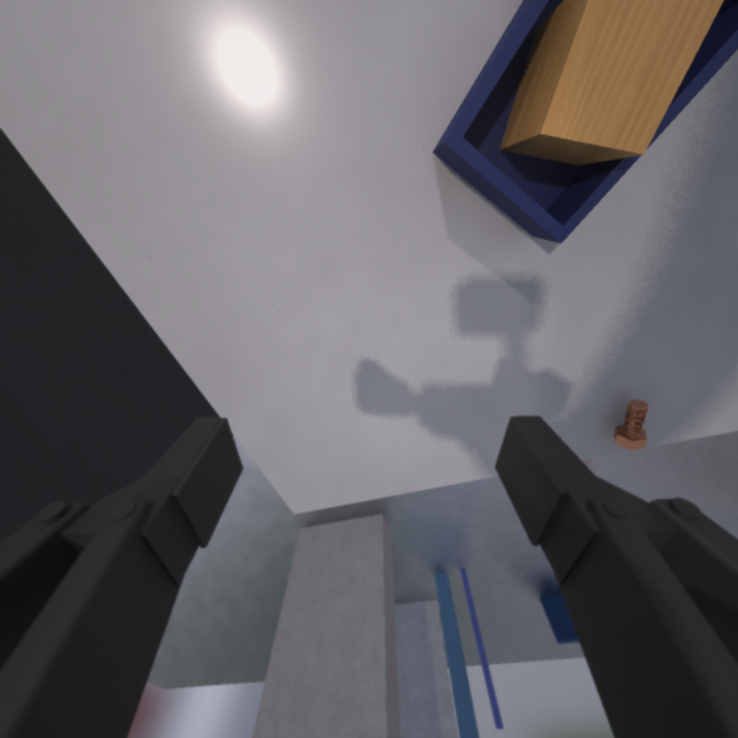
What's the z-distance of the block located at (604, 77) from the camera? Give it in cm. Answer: 10.6 cm.
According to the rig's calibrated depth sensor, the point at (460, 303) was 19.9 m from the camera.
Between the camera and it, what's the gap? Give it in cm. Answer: Roughly 19.9 cm. The 19.9 m figure must have the wrong number or unit.
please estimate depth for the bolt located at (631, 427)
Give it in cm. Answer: 23.6 cm.
